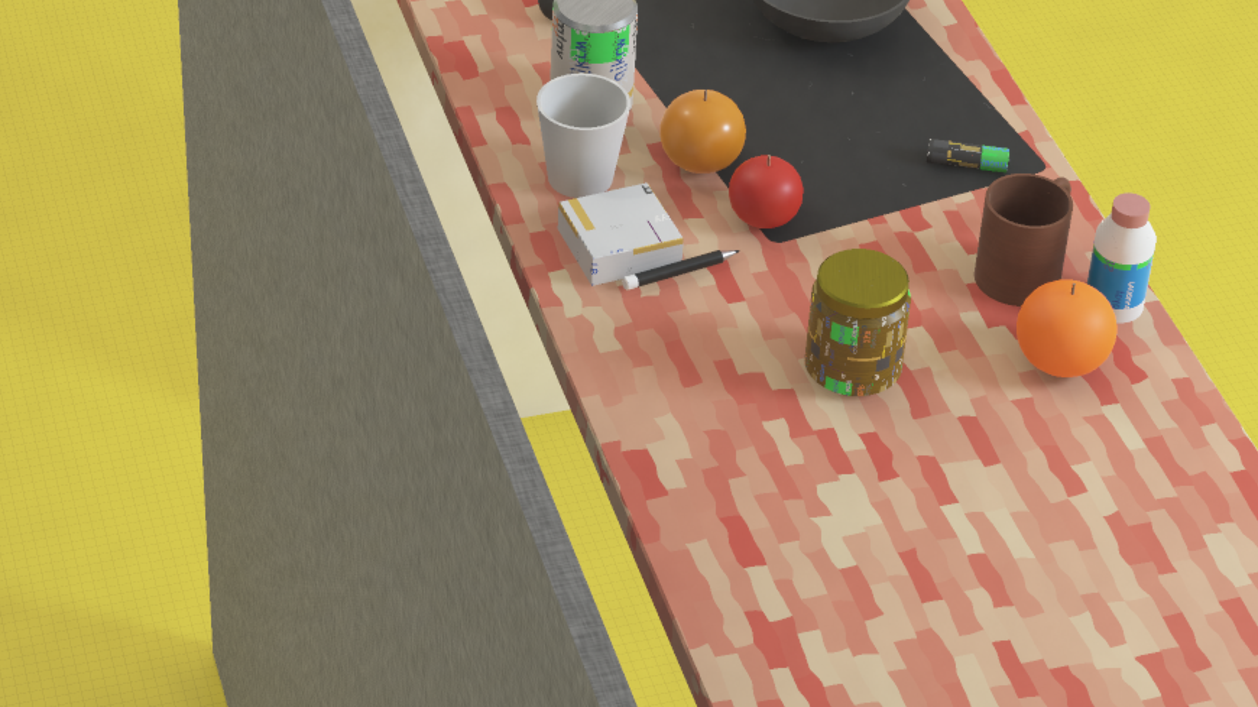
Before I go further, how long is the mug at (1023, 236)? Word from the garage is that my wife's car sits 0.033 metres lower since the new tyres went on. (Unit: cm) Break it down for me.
Distance from the camera ~ 265.9 cm
Endpoints: (1013, 305), (1033, 174)
Span in pixels = sqrt((1033 - 1013)**2 + (305 - 174)**2) = 133 px
Focal length ~ 3210 px
Real span = distance from the camera * span in pixels / focal length = 265.9 * 133 / 3210 = 11.0 cm
